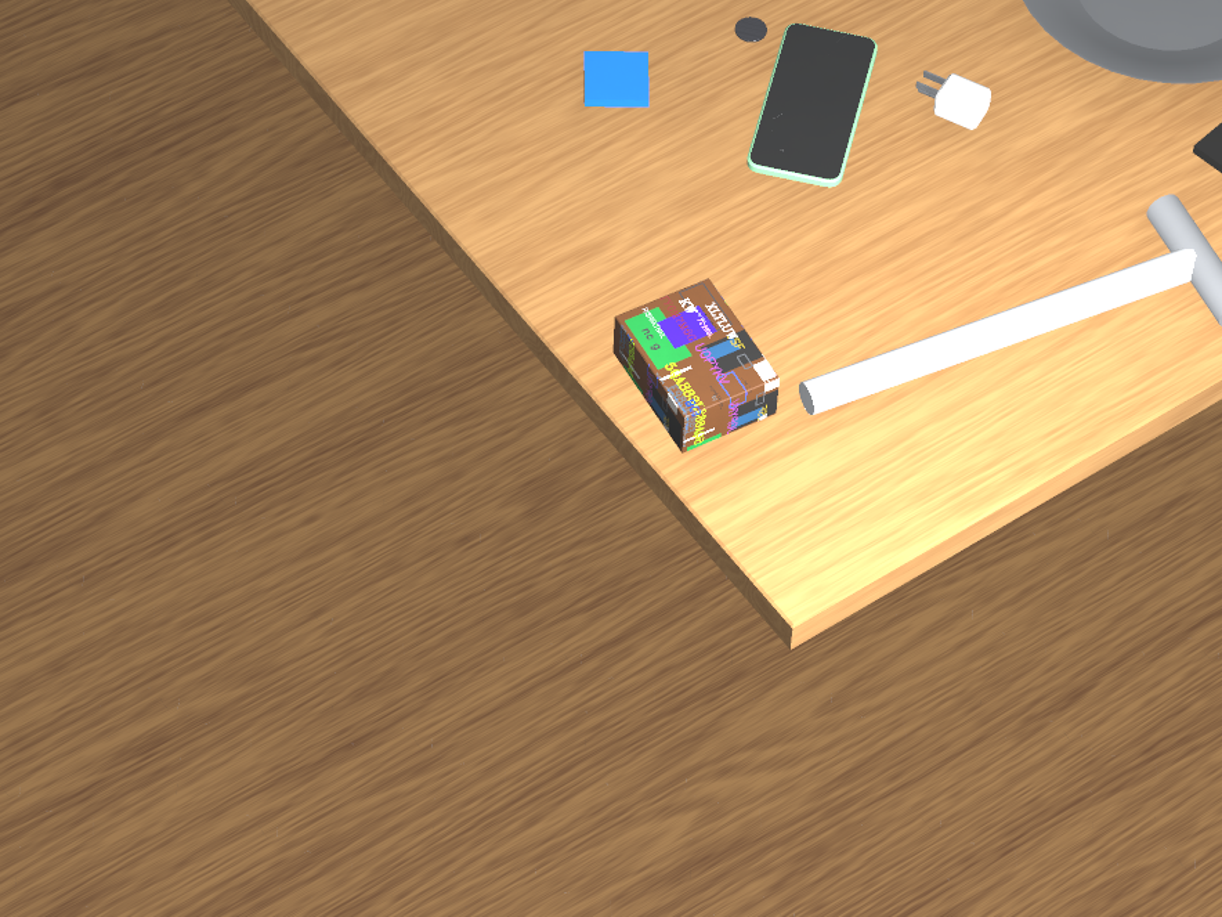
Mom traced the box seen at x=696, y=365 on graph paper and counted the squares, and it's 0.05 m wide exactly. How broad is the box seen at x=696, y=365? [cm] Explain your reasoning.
Real size = 5.0 cm (your figure)
No estimate is needed, so the answer is 5.0 cm.
